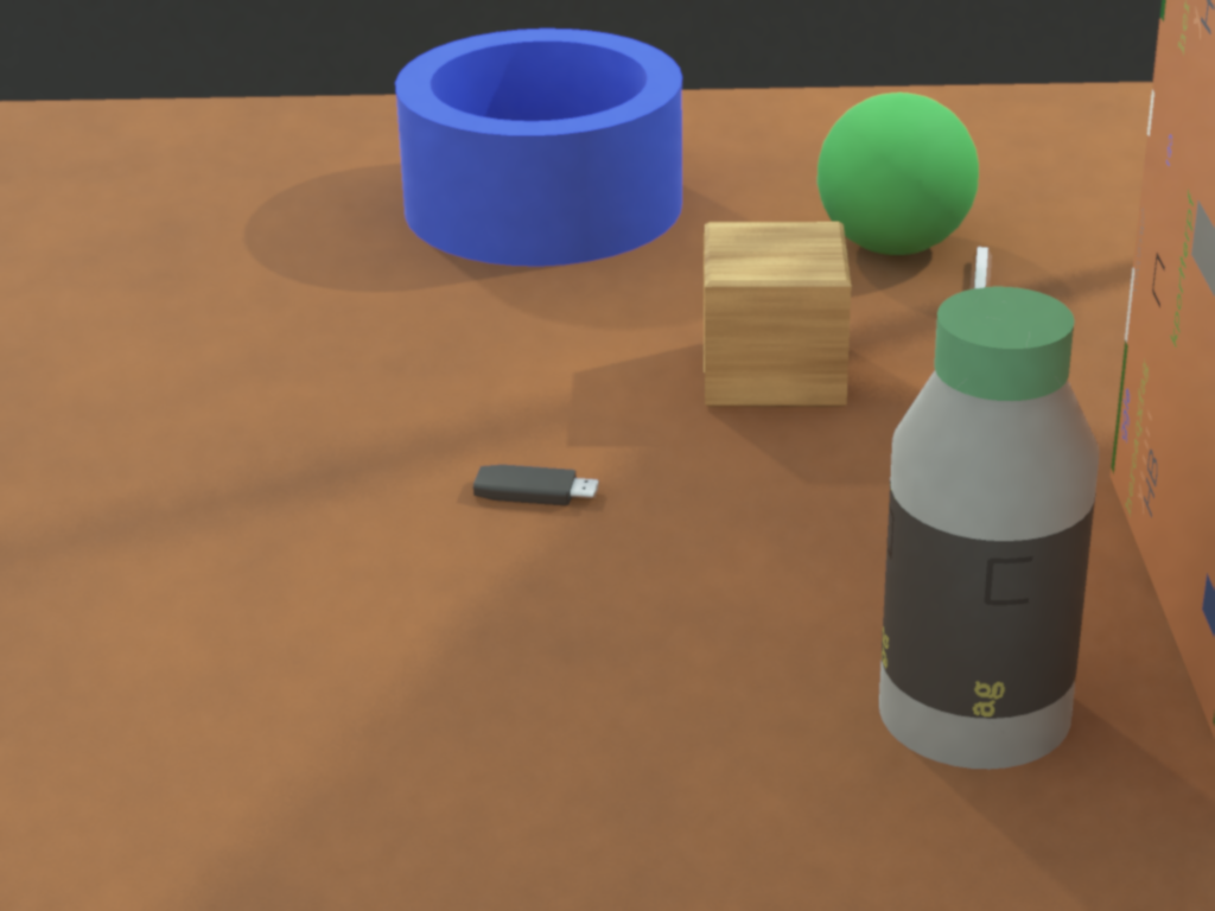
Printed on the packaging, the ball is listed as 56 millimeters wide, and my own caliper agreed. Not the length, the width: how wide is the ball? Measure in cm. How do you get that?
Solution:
Actual span: about 5.6 cm (given)
So the width is 5.6 cm.
